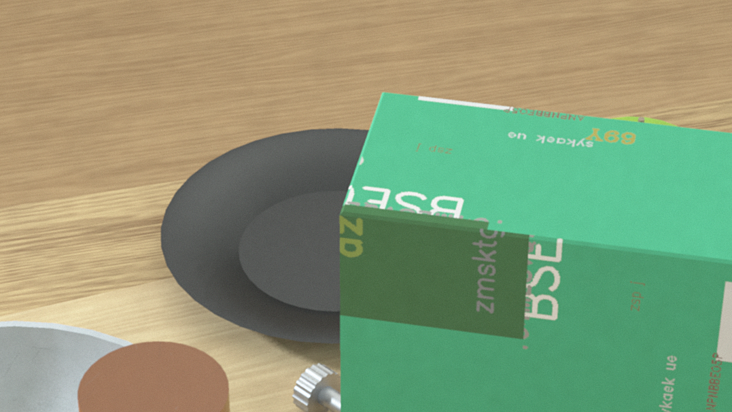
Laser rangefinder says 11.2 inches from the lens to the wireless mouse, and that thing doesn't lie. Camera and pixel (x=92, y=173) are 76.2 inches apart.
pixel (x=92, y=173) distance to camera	76.2 inches
